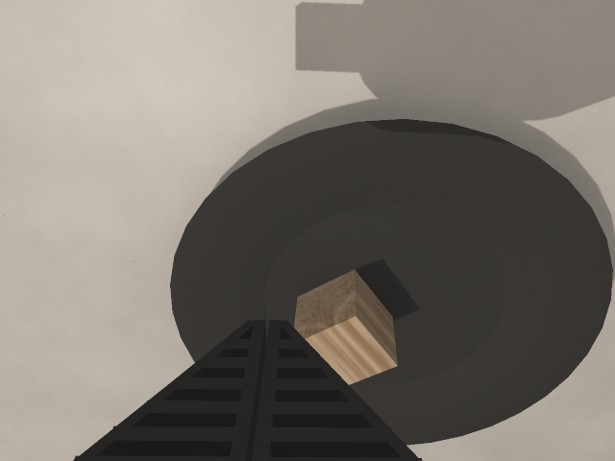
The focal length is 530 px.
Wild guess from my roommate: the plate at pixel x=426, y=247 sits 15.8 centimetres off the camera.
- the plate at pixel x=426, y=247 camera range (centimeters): 24.7
